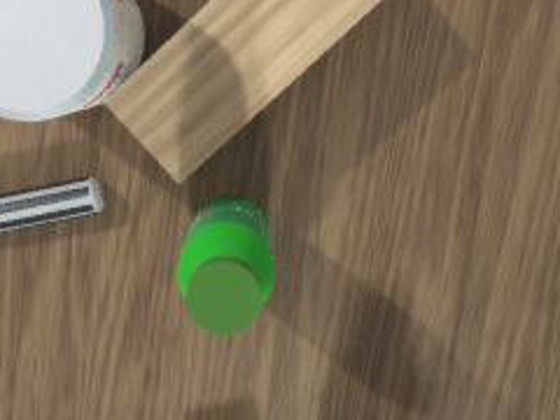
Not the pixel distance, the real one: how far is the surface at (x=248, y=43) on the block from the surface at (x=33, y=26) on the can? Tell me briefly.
Estimated: 0.103m.

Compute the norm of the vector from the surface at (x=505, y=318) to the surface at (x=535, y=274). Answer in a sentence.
They're about 0.03m apart.

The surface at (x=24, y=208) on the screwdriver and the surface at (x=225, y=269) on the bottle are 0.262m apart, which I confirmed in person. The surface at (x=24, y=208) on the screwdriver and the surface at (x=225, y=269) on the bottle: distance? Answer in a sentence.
It comes to 0.262m.

